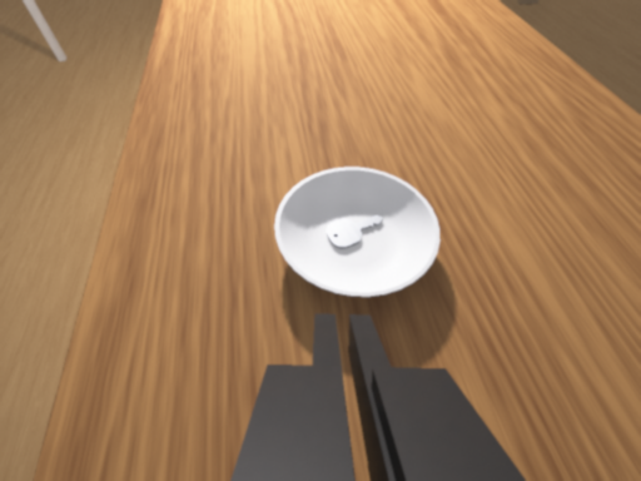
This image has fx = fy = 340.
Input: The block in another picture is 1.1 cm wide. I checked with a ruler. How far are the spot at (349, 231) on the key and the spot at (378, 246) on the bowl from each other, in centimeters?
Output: 2.5
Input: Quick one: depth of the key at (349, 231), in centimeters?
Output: 26.2
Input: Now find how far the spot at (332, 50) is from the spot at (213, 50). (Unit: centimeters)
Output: 15.8
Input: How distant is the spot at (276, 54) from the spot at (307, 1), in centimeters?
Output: 18.2
